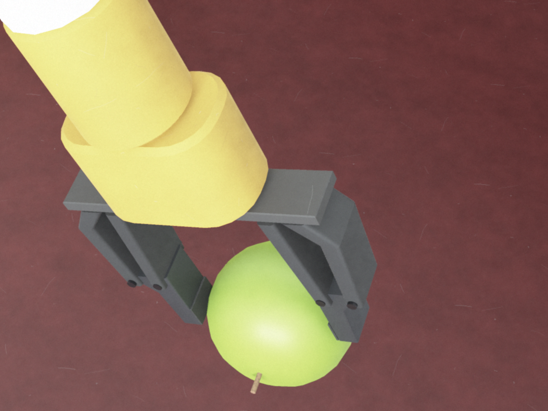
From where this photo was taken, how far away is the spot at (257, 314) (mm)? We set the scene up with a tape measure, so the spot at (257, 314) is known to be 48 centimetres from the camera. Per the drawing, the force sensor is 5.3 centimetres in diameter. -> 480 mm
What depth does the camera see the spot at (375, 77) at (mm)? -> 2016 mm
